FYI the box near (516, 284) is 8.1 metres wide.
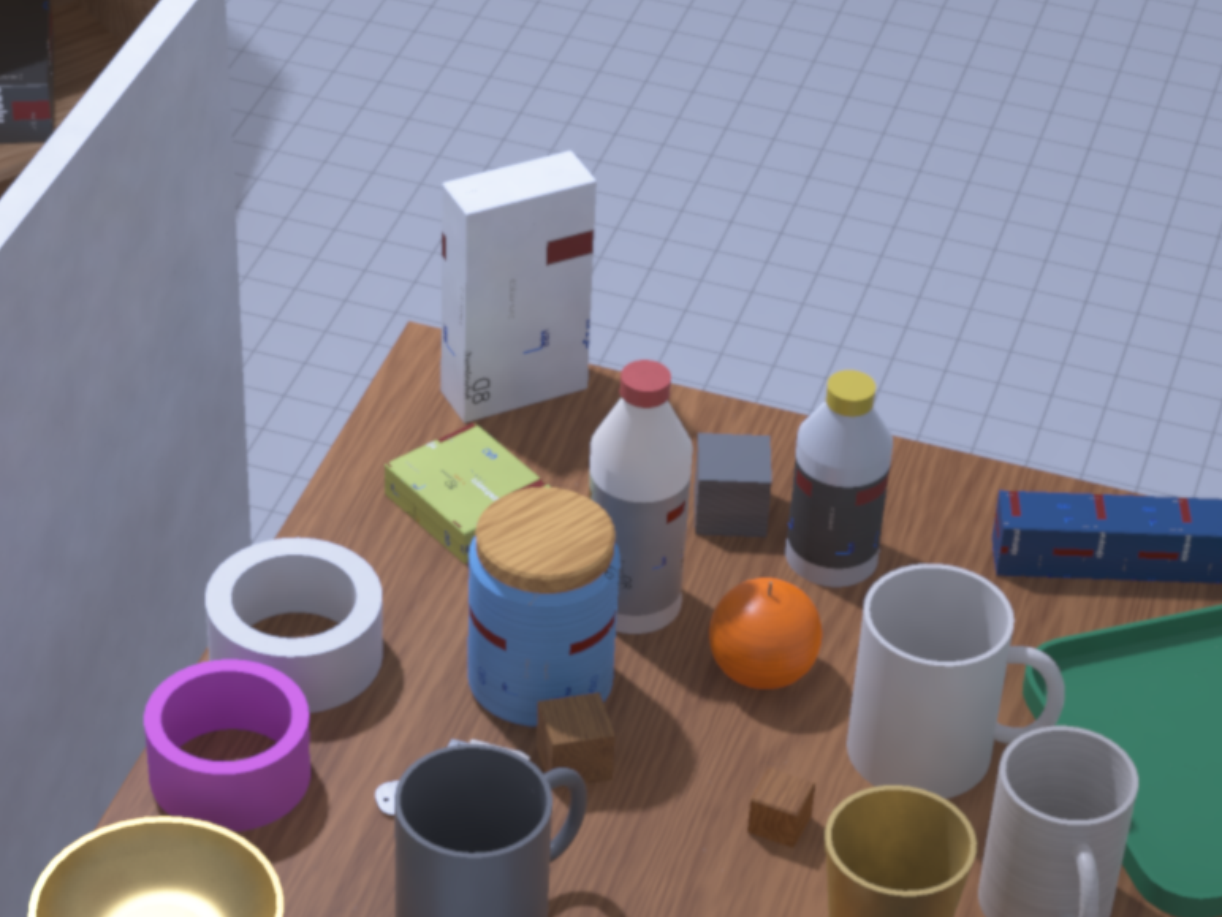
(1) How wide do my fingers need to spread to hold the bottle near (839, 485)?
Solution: 0.06 metres
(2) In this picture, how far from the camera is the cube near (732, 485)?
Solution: 2.08 metres
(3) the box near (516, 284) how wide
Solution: 8.1 metres can't be right. It looks like about 0.1 metres.
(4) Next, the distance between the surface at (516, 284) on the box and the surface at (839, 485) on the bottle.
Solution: 0.26 metres
